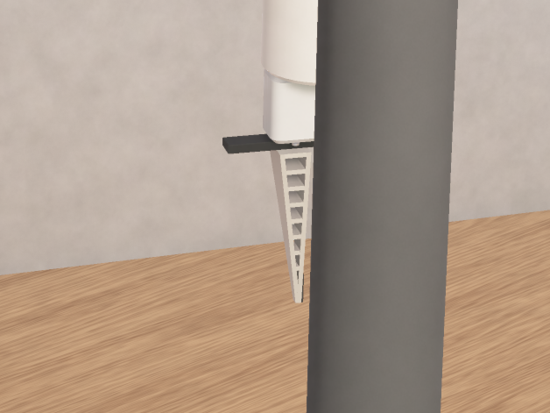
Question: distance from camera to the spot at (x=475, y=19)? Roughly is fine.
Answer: 426 centimeters

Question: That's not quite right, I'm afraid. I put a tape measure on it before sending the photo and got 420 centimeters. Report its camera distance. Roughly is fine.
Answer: 420 centimeters

